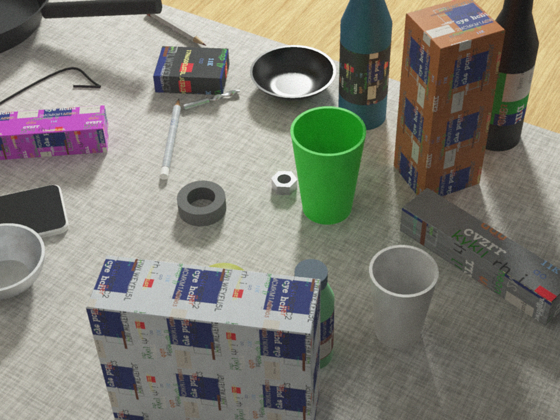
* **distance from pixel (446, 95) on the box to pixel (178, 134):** 35.8 centimetres
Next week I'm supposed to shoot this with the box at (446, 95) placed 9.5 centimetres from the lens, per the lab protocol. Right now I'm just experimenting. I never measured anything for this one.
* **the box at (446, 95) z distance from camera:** 100 centimetres
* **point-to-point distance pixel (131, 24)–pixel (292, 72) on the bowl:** 25.6 centimetres
